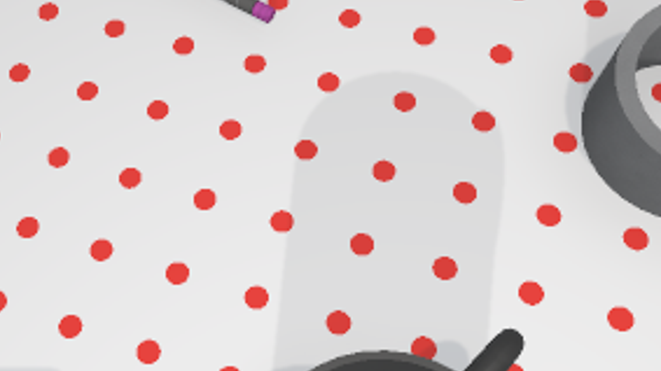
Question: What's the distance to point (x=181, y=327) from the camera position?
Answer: Approx. 38.5 centimeters.

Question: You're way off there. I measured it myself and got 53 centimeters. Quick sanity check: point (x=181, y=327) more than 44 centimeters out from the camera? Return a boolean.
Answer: True

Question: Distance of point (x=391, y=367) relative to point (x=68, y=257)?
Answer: Approx. 25.1 centimeters.

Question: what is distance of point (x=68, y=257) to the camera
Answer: Approx. 54.5 centimeters.

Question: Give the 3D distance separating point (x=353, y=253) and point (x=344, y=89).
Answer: Approx. 12.2 centimeters.

